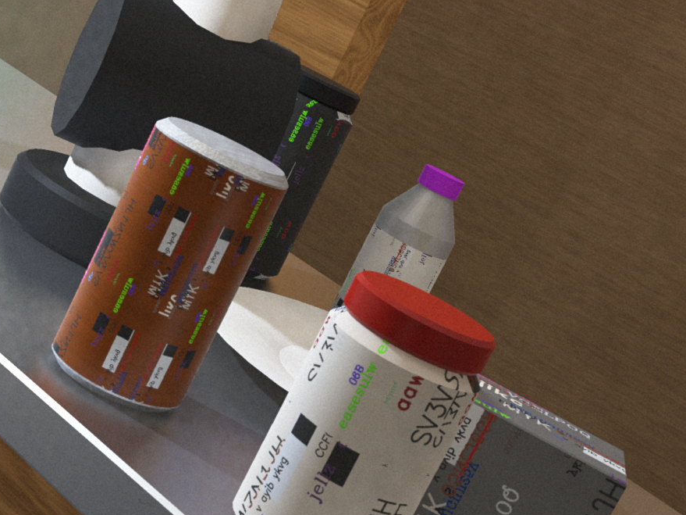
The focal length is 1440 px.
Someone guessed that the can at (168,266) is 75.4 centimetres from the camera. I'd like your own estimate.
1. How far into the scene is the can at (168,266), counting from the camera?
Approx. 62.5 centimetres.
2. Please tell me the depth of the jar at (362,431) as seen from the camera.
Approx. 53.8 centimetres.
